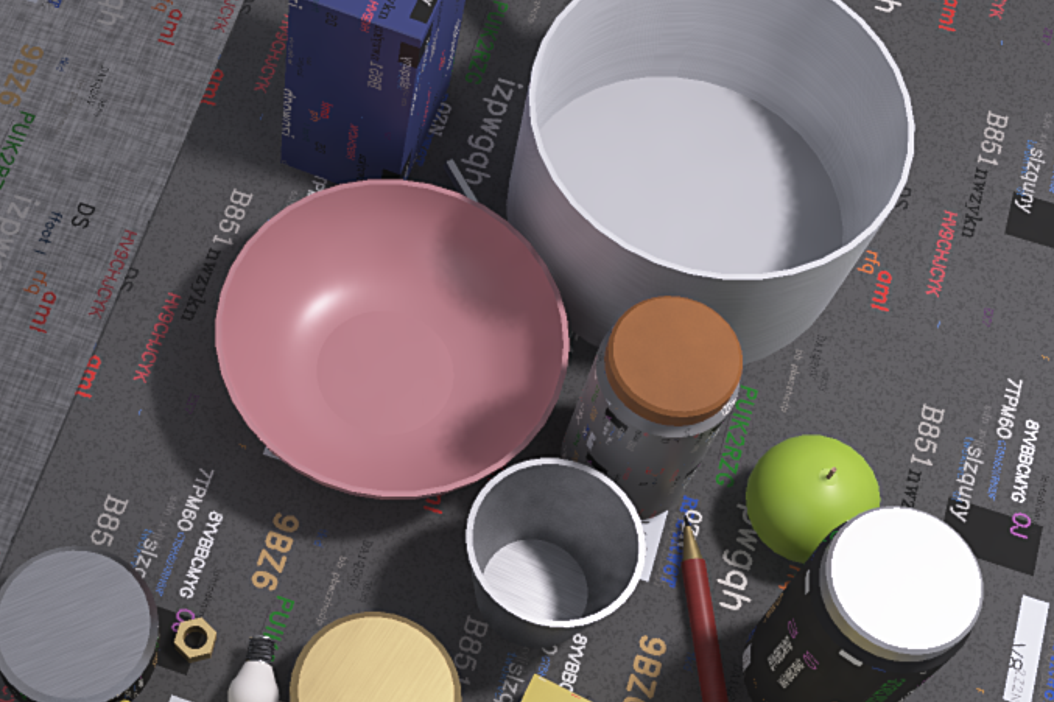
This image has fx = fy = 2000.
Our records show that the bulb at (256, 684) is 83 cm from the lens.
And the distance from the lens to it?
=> 83 cm
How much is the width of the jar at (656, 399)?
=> 5.5 cm
